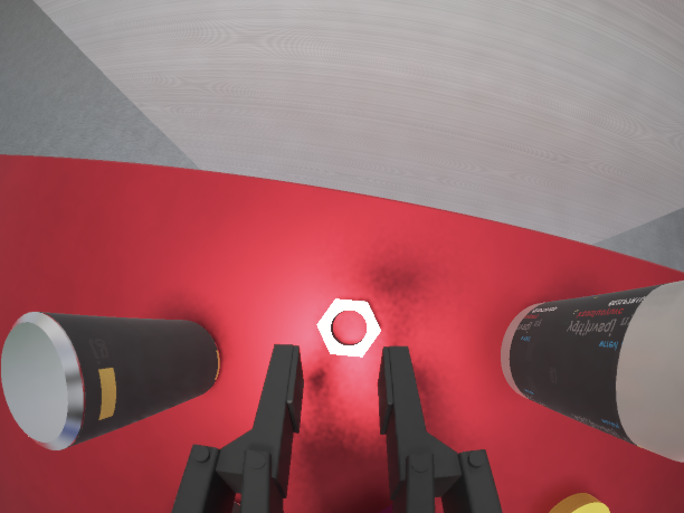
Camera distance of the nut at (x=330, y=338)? about 7.9 inches
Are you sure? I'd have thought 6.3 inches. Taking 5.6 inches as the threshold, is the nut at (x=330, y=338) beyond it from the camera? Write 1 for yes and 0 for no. 1
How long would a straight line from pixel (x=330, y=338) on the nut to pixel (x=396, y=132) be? about 19.3 inches
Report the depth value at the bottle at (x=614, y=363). about 3.8 inches
